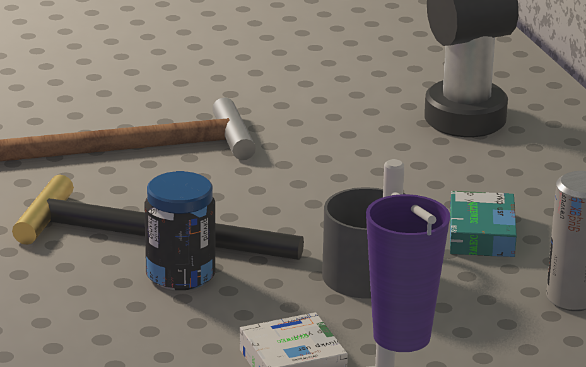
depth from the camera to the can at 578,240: 1.96 m
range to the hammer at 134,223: 2.11 m
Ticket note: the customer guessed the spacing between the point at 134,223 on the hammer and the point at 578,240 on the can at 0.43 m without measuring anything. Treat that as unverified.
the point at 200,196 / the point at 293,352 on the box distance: 0.2 m
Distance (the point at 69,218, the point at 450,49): 0.5 m
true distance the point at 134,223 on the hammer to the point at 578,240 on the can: 0.47 m
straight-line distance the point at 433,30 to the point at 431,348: 0.51 m
